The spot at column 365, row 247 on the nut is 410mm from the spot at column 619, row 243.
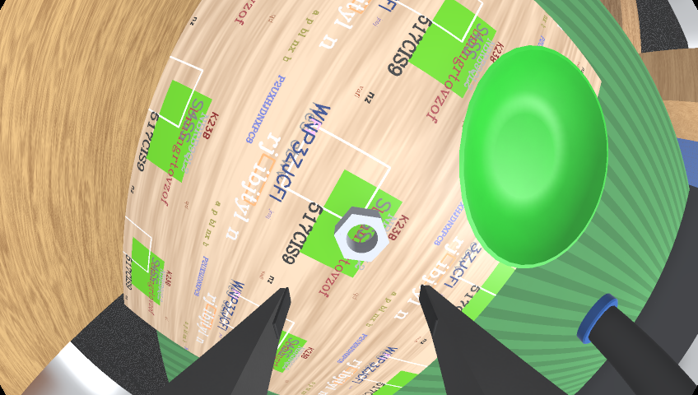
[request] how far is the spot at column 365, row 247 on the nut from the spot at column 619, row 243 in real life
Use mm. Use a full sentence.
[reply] Measured in 3D, the distance from the spot at column 365, row 247 on the nut to the spot at column 619, row 243 is 410mm.
